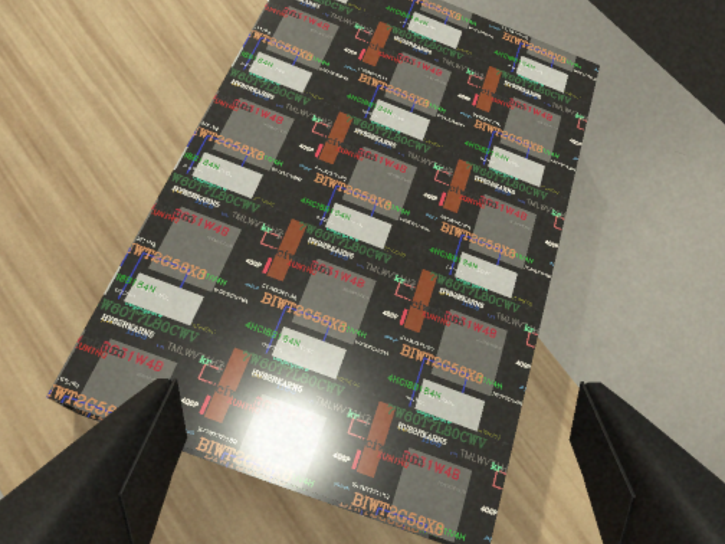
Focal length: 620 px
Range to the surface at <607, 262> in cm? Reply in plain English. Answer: Depth: 29.8 cm.
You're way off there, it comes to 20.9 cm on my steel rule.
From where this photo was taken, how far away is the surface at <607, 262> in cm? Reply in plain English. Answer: 20.9 cm, as you mentioned.
